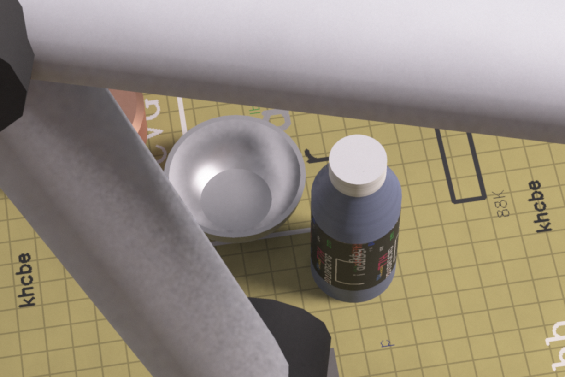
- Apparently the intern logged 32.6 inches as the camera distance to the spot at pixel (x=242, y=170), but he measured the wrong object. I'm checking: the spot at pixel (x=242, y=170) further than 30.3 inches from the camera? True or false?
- true
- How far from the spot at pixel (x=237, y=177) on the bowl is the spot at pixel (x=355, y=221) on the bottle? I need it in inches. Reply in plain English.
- Approximately 5.1 inches.
